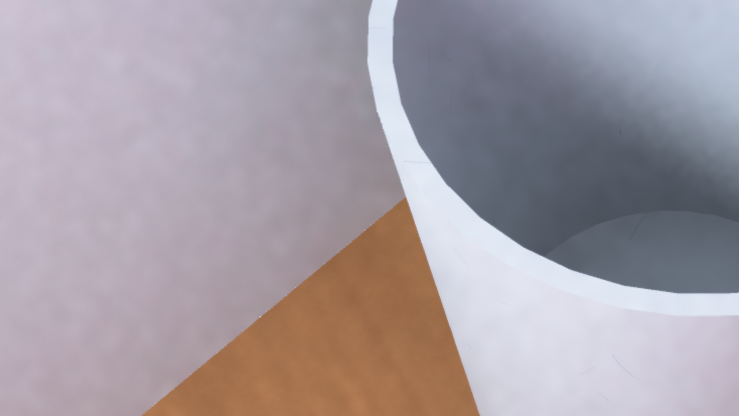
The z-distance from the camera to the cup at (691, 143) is 48 cm.
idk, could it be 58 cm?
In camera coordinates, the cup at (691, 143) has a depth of 48 cm.
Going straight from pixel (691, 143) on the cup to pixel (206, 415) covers 8 cm.
